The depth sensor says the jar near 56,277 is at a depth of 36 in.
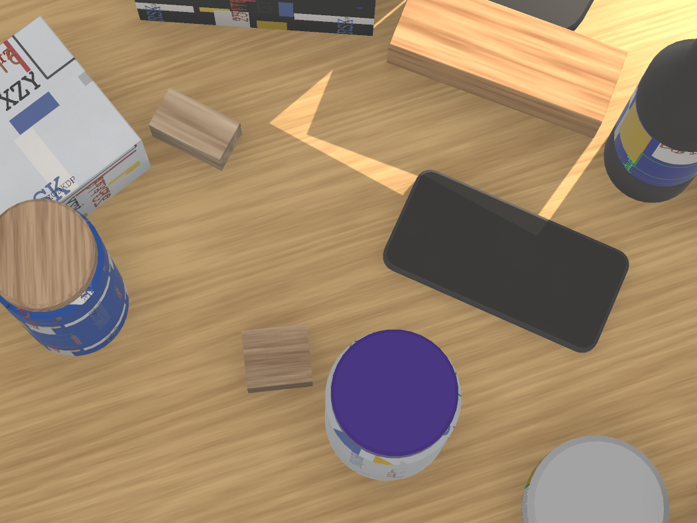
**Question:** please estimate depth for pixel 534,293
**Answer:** 41.8 in.

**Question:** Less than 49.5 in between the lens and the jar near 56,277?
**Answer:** Yes.

